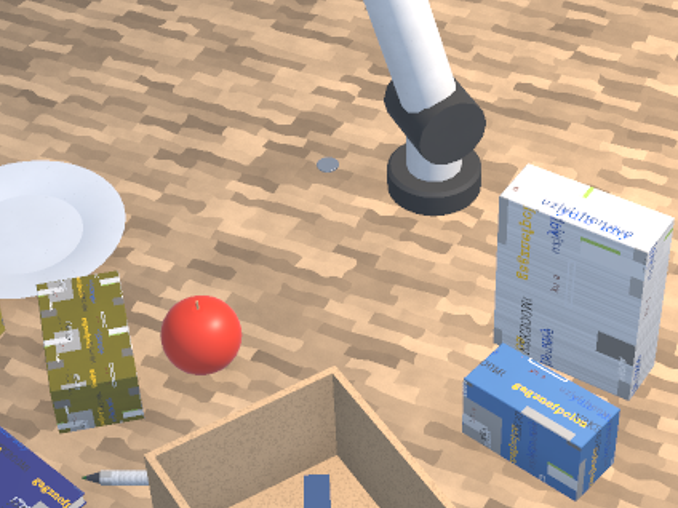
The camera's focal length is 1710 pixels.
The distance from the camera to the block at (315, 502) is 158 centimetres.
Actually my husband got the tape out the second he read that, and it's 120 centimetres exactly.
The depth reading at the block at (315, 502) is 120 centimetres.
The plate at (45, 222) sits 145 centimetres from the camera.
